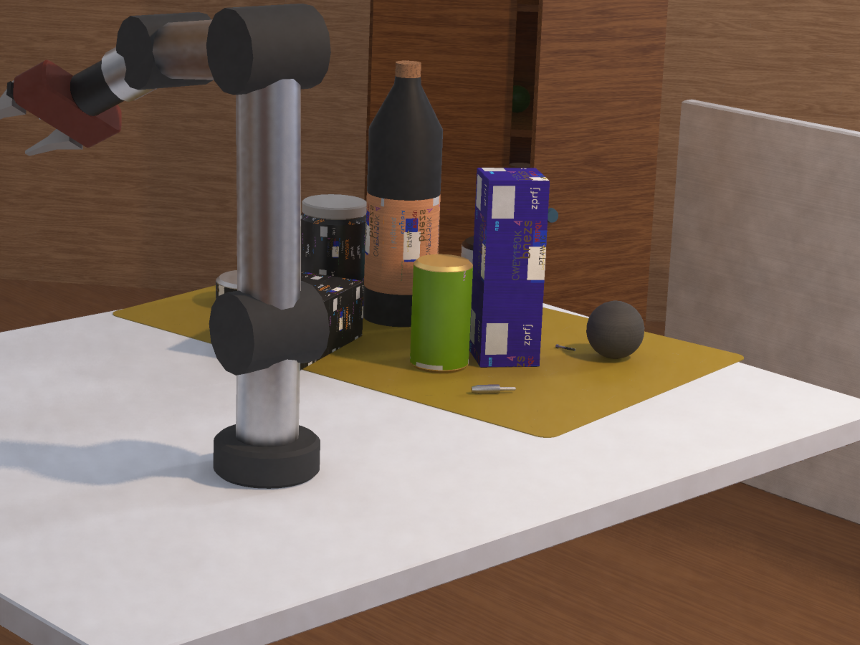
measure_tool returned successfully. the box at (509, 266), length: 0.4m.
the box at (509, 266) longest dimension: 0.4m.
